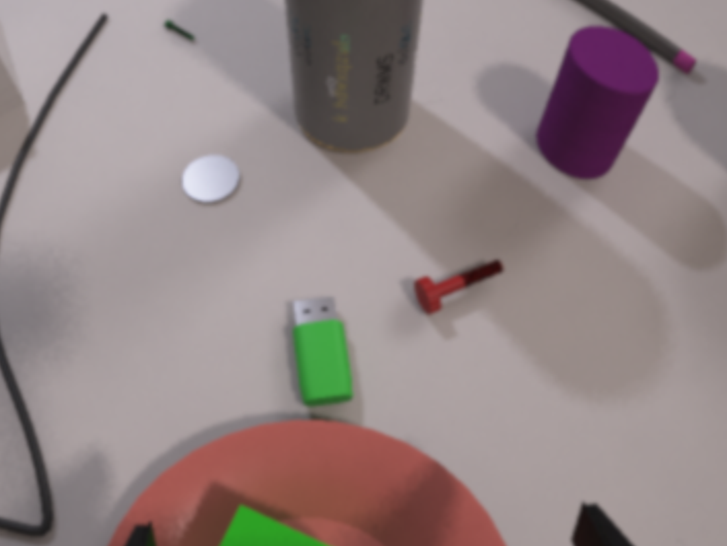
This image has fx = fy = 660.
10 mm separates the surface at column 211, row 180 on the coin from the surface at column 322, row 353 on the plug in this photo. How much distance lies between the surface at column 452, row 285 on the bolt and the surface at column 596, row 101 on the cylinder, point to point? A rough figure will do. 10 centimetres.
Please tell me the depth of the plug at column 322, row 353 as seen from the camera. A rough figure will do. 24 centimetres.
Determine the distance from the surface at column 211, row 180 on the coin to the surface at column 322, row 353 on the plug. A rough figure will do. That 10 mm doesn't fit this picture. I'd estimate 10 centimetres.
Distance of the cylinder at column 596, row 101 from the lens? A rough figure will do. 25 centimetres.
